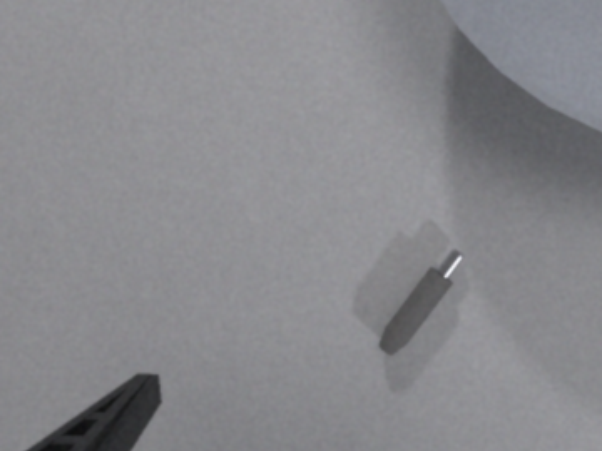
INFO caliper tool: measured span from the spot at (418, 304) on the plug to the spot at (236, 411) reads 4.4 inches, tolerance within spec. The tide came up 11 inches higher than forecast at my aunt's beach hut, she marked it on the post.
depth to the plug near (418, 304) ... 10.5 inches.
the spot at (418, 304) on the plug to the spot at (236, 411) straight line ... 4.4 inches.
